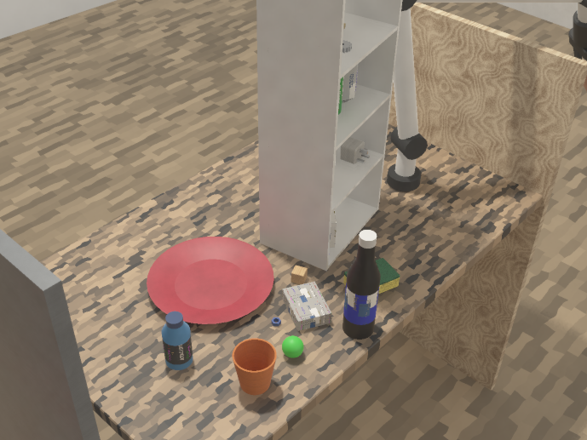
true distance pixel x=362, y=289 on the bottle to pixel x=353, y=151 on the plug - 0.35m
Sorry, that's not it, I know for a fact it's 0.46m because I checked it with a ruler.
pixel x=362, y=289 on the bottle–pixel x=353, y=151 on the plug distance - 0.46m
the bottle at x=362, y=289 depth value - 1.74m
